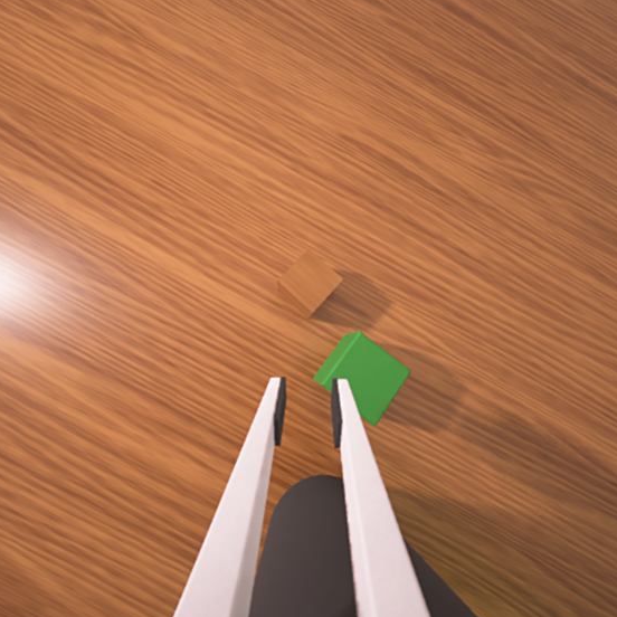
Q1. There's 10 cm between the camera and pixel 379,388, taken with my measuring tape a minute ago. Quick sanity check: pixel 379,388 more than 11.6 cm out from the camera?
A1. Nope

